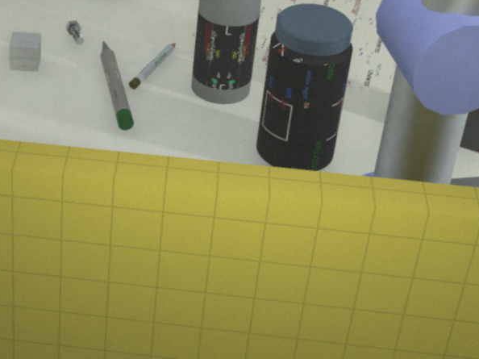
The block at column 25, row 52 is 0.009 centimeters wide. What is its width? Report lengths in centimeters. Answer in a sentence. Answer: Roughly 2.8 centimeters. The 0.009 centimeters figure must have the wrong number or unit.
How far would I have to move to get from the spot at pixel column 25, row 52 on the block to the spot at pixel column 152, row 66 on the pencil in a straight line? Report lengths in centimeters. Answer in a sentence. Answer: It comes to 11.4 centimeters.
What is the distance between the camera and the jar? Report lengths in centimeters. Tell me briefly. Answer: 84.5 centimeters from the camera.
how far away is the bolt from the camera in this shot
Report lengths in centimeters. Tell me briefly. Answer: Approximately 105.1 centimeters.
